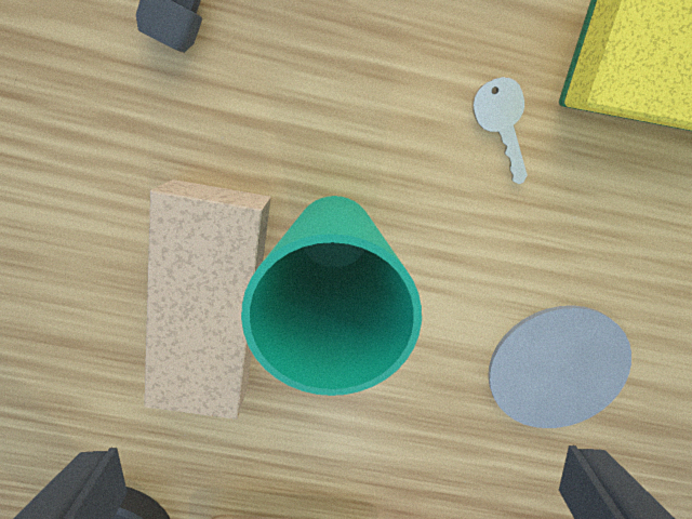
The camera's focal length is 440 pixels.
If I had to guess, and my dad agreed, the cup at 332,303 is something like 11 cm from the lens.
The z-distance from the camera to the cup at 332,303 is 23 cm.
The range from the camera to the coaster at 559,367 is 29 cm.
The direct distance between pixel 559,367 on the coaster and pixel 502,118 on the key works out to 17 cm.
